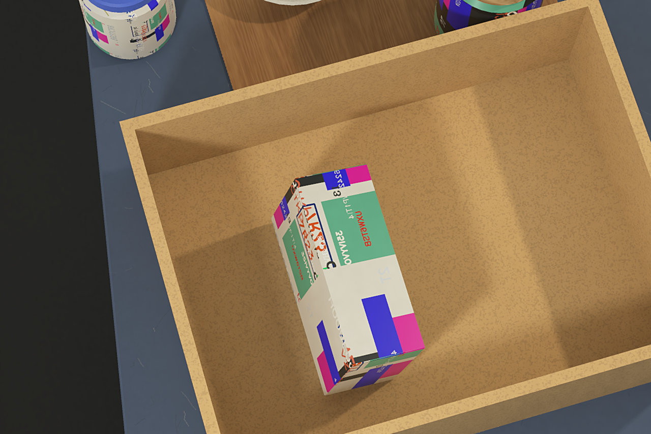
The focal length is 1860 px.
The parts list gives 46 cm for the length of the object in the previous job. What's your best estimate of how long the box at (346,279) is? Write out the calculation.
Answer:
Distance ≈ 149.9 cm
Edges: (315, 174), (378, 382)
Apparent size = √((378 − 315)² + (382 − 174)²) = 217 px
Real size = distance × apparent size / focal length = 149.9 × 217 / 1860 = 17.5 cm
